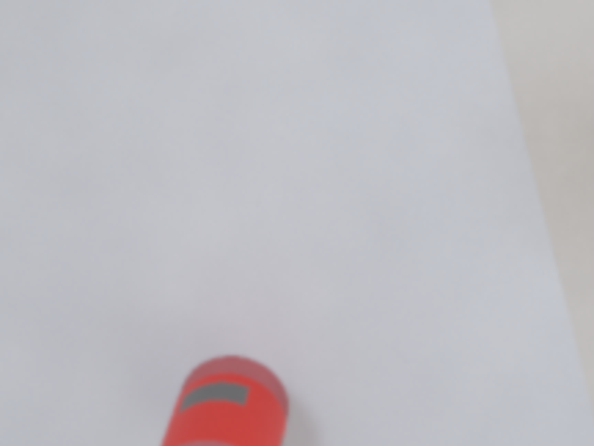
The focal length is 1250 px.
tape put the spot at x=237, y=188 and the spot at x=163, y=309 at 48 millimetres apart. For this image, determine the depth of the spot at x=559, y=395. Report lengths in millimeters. 398 millimetres.
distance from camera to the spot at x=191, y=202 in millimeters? 385 millimetres.
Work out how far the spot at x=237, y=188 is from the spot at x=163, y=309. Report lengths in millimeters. 48 millimetres.
